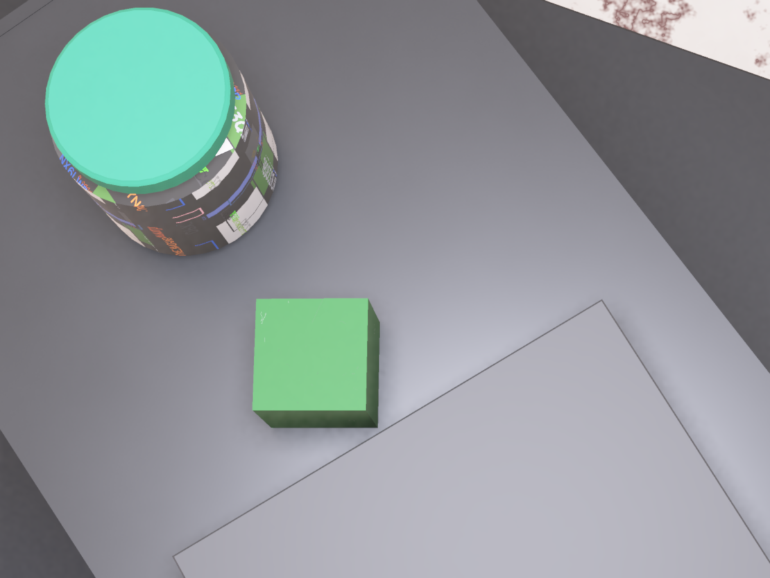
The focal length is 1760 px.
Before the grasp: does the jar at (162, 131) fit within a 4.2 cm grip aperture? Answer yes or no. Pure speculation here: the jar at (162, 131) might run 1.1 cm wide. no
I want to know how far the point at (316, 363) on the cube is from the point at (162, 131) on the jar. It comes to 12.2 cm.
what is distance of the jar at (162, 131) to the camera Close to 74.1 cm.
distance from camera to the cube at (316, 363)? Looks like 77.3 cm.
